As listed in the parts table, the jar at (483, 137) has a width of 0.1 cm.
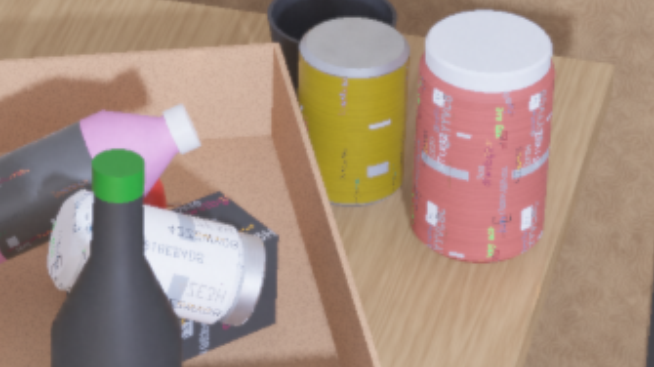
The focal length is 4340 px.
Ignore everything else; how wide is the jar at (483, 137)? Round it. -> Roughly 0.1 metres. The 0.1 cm figure must have the wrong number or unit.
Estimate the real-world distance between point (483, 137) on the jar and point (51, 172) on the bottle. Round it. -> approx. 0.3 metres
